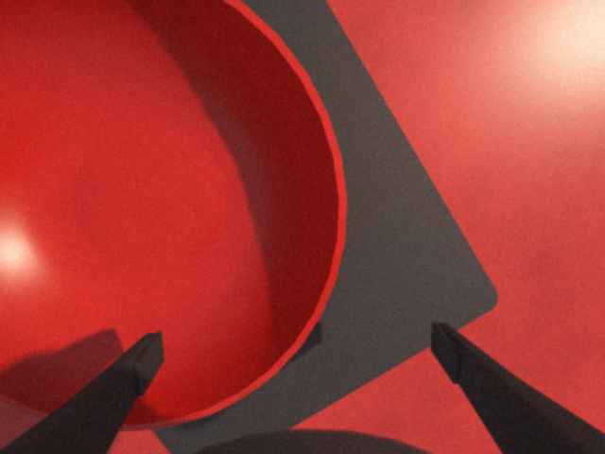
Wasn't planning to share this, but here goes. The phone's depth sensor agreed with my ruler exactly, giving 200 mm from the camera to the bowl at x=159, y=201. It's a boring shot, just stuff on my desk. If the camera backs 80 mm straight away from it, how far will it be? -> 280 mm
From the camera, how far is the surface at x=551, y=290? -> 216 mm
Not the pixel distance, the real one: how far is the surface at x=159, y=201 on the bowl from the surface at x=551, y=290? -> 208 mm
